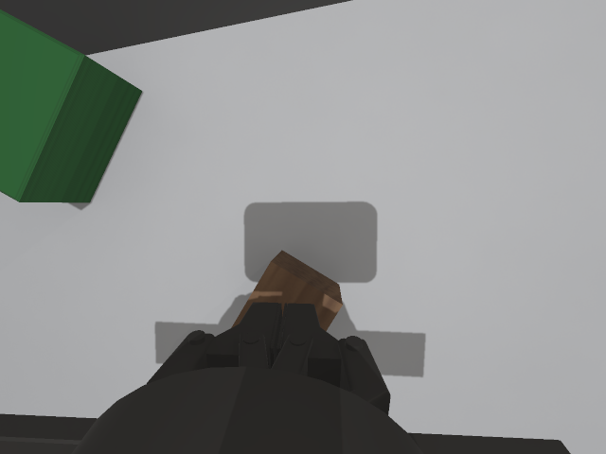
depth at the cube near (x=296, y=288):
125 mm.
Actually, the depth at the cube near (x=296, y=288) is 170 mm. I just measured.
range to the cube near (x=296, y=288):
170 mm.
